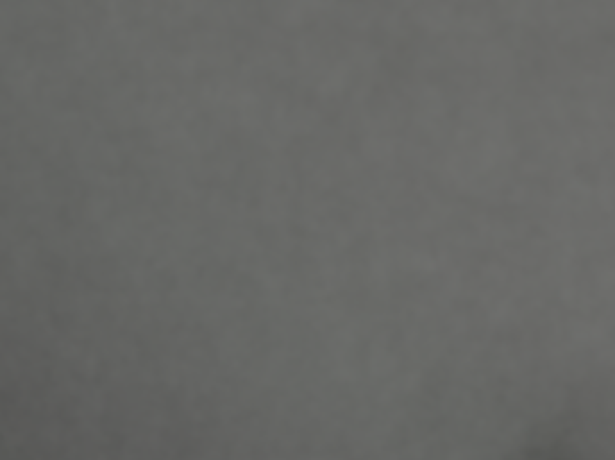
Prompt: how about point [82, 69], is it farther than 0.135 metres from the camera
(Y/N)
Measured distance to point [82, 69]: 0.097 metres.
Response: N.

